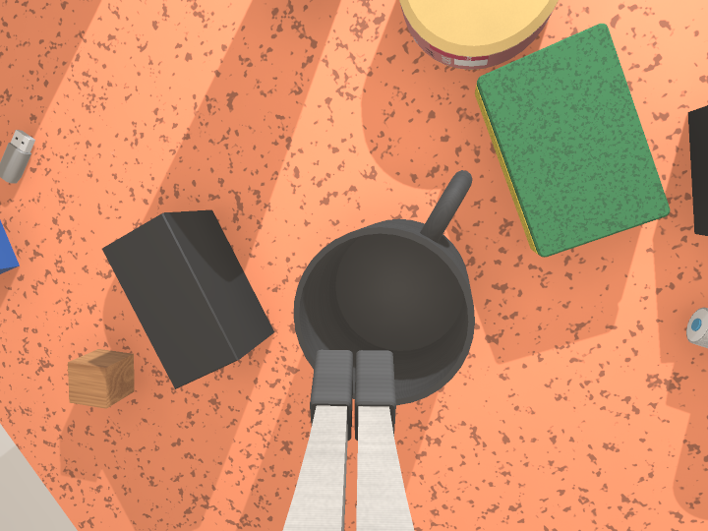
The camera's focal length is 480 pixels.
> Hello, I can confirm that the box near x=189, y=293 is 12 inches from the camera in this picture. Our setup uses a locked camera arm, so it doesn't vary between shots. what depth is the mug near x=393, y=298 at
13.4 inches.
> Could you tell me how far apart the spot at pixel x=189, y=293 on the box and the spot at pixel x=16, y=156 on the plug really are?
8.1 inches.
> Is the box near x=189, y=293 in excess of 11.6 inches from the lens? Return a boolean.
True
